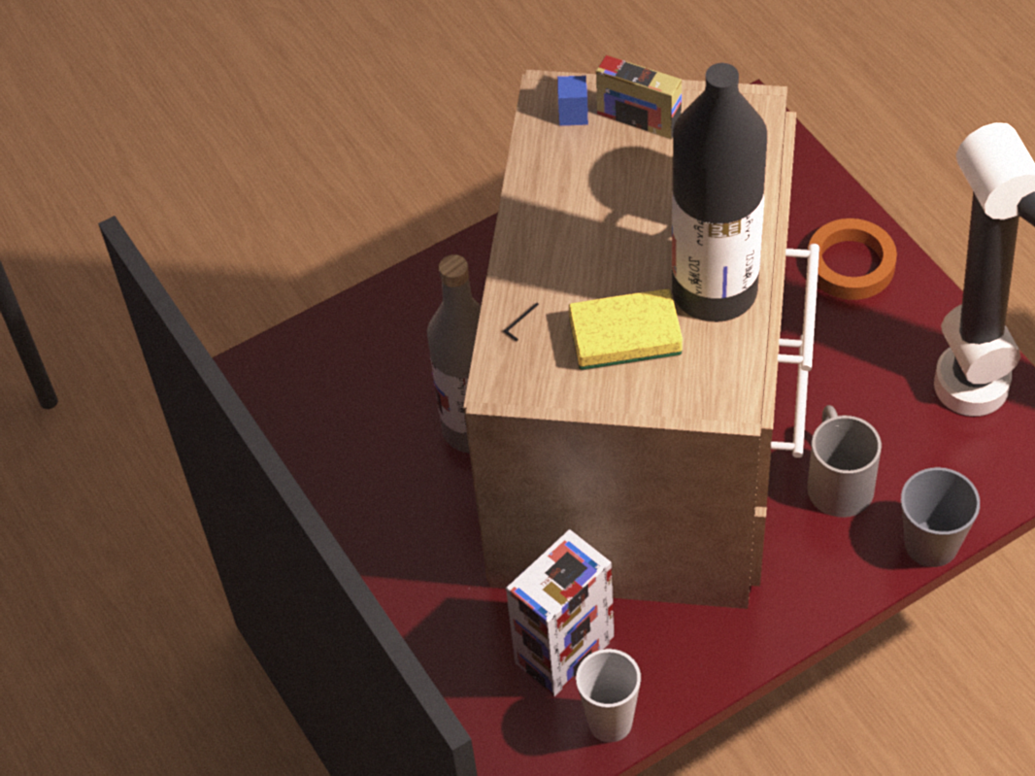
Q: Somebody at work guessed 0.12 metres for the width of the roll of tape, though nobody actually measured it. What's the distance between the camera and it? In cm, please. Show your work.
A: Actual span ~ 9.7 cm
Endpoints: (818, 265), (895, 250)
Span in the image = sqrt((895 - 818)**2 + (265 - 250)**2) = 78 px
Focal length ~ 2100 px
Distance from the camera = focal length * actual span / span in the image = 2100 * 9.7 / 78 = 261.2 cm
